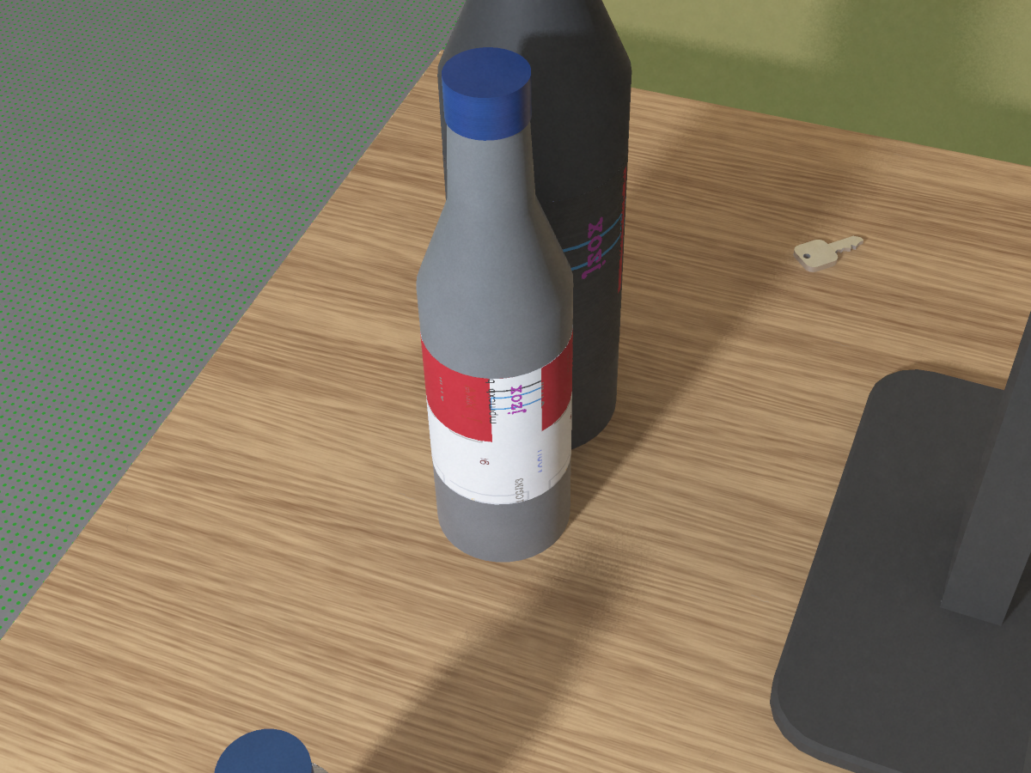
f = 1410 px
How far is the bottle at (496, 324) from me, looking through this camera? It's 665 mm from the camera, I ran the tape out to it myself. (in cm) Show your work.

Distance ≈ 66.5 cm (from the question)
Answer: 66.5 cm
